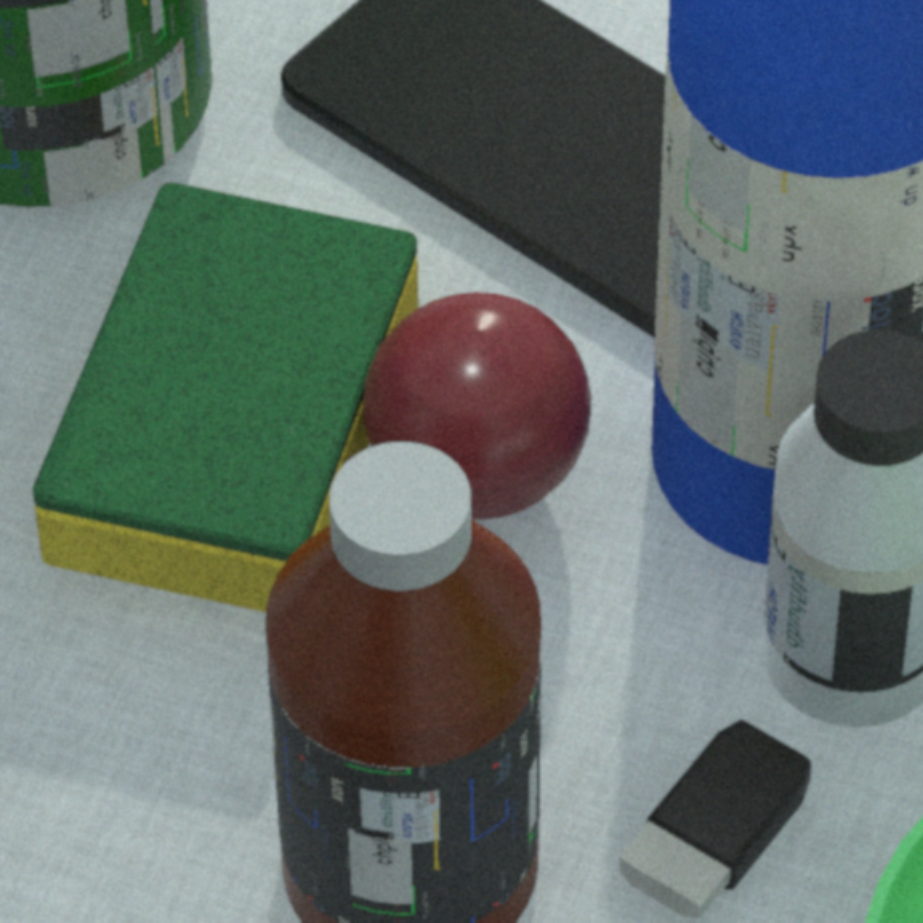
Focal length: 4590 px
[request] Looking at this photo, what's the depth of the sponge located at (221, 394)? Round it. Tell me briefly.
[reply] It's 114 centimetres away.
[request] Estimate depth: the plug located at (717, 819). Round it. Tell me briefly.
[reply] 109 centimetres or so.
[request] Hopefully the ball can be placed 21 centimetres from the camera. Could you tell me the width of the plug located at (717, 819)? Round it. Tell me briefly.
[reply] Just about 3 centimetres.
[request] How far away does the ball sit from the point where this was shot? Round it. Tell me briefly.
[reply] Around 111 centimetres.
